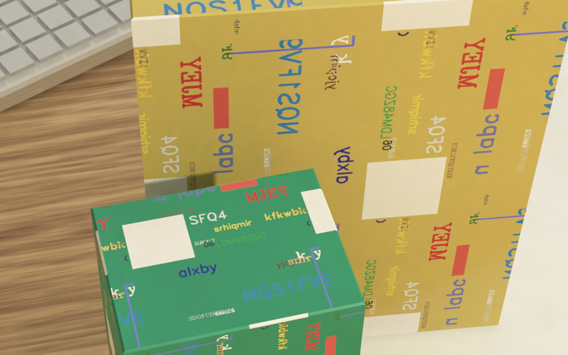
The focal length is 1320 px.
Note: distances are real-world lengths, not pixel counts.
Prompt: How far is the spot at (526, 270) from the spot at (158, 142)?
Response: 241 mm

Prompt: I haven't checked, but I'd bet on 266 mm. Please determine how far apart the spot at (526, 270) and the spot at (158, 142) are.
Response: 241 mm

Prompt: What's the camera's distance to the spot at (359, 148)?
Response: 553 mm

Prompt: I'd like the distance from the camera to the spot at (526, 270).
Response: 687 mm

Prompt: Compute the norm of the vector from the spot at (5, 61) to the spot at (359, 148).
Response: 289 mm

